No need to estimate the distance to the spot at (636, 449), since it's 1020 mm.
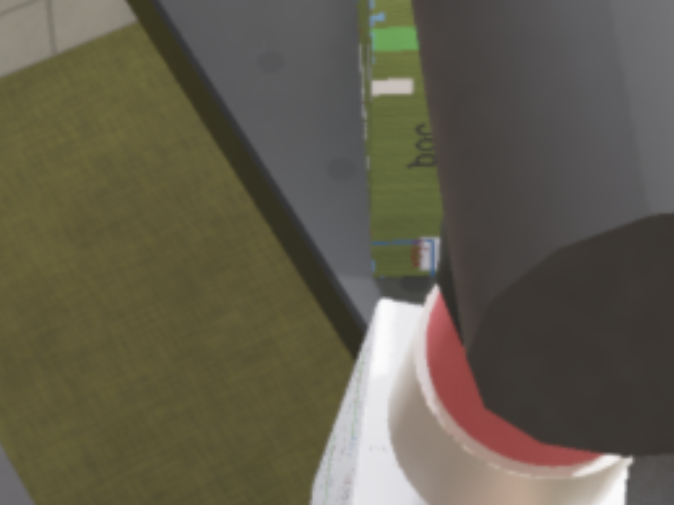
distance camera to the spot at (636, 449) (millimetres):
1020
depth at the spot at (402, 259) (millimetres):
1563
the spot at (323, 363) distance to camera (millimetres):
2458
